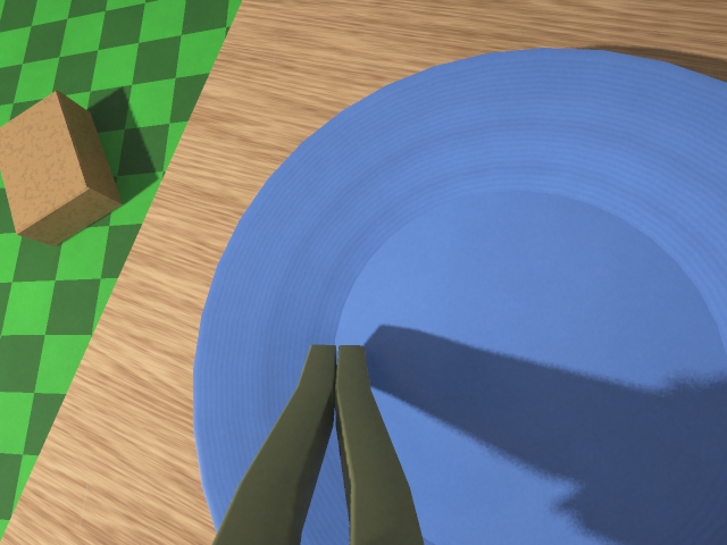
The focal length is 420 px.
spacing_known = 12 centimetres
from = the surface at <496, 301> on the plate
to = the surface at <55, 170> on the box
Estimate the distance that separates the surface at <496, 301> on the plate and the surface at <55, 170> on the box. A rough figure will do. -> 12 centimetres
